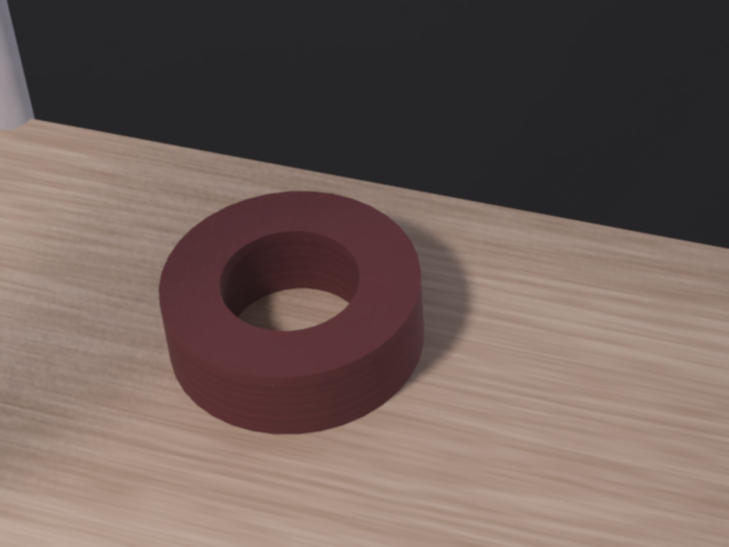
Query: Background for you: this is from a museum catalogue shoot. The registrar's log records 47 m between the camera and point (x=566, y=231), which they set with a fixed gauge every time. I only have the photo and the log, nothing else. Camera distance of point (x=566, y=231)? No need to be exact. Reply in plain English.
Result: 47 m can't be right. It looks like about 47 cm.
